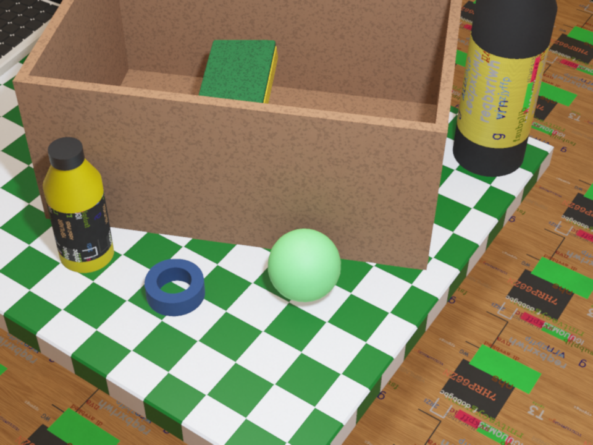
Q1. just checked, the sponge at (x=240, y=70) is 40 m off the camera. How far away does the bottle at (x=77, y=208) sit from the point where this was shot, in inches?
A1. 34.8 inches

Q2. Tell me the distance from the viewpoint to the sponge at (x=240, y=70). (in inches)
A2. That 40 m doesn't fit this picture. I'd estimate 40 inches.

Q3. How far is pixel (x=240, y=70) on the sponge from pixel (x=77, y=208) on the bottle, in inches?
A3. 9.4 inches

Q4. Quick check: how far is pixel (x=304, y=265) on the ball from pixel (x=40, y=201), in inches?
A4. 12 inches

